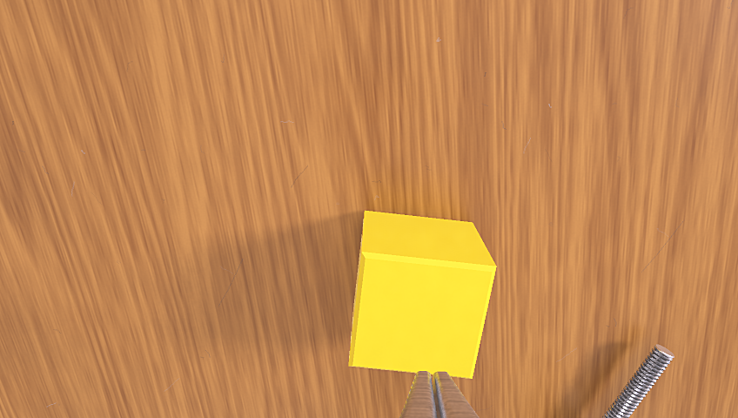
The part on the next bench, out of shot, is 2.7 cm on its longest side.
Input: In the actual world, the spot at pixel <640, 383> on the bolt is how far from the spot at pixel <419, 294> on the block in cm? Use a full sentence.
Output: The spot at pixel <640, 383> on the bolt and the spot at pixel <419, 294> on the block are 11.3 cm apart.
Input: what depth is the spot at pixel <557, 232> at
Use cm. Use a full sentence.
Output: The distance from the camera to the spot at pixel <557, 232> is 18.7 cm.
